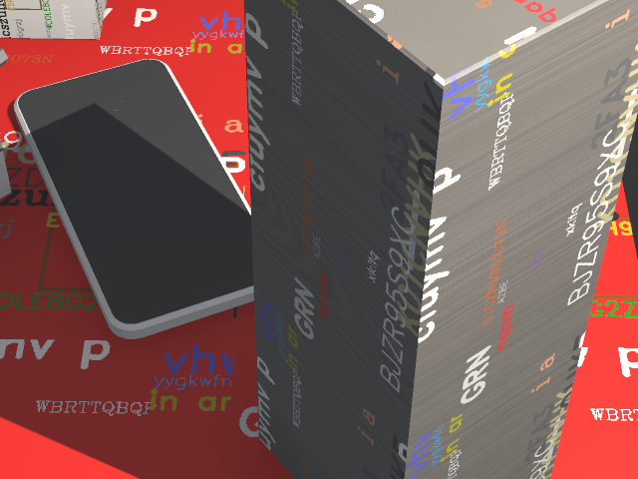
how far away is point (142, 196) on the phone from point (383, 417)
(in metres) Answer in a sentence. Measured in 3D, the distance from point (142, 196) on the phone to point (383, 417) is 0.2 m.
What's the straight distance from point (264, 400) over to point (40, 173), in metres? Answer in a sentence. In the real scene, point (264, 400) and point (40, 173) are separated by 0.17 m, point to point.
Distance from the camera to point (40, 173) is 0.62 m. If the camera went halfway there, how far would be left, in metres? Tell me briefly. That comes to 0.31 m.
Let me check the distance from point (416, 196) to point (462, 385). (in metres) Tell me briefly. Going straight from point (416, 196) to point (462, 385) covers 0.09 m.
